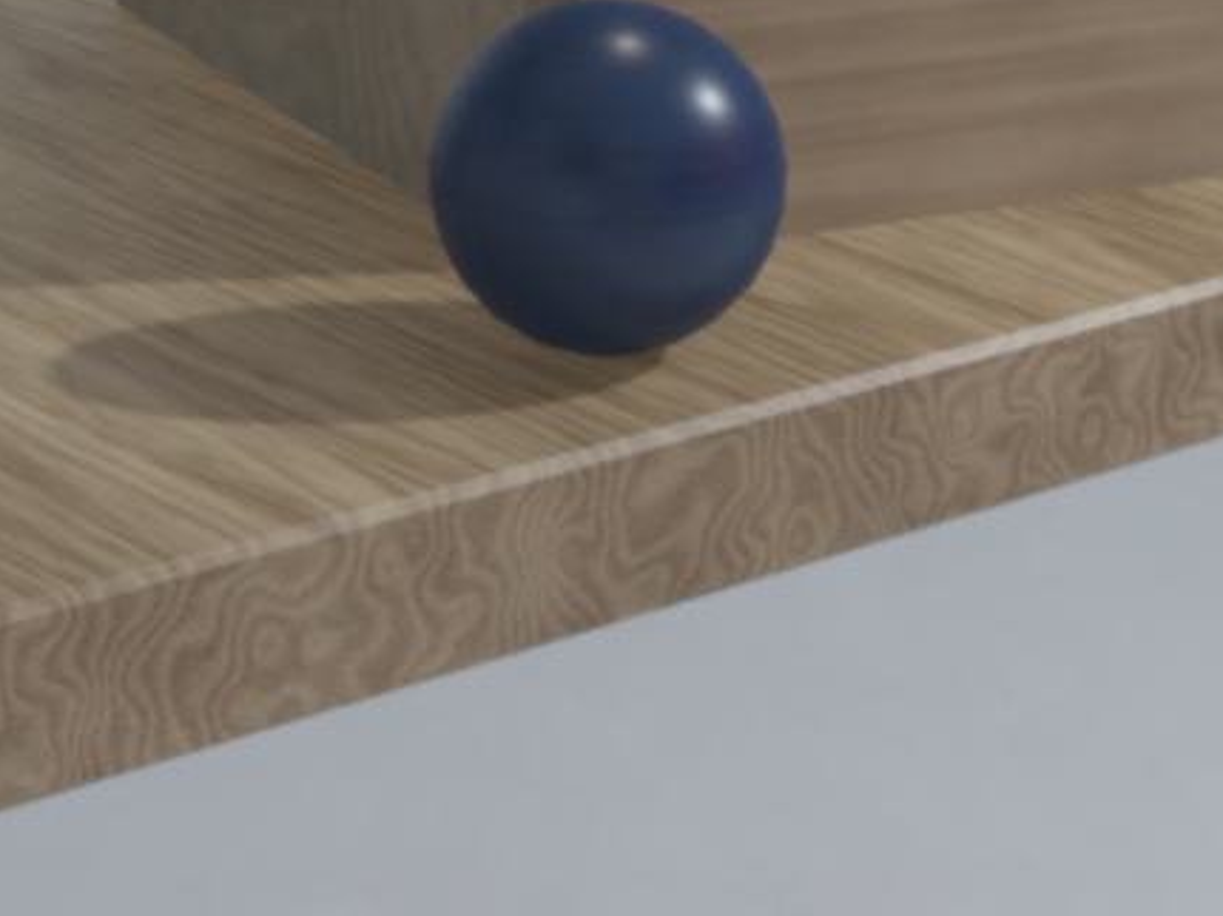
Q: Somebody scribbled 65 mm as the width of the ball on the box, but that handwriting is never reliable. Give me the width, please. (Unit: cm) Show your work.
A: Depth ≈ 63.6 cm
Edge pixels: (481, 50), (732, 301)
Span in pixels = √((732 − 481)² + (301 − 50)²) = 355 px
Focal length ≈ 4100 px
Actual span = depth × span in pixels / focal length = 63.6 × 355 / 4100 = 5.5 cm
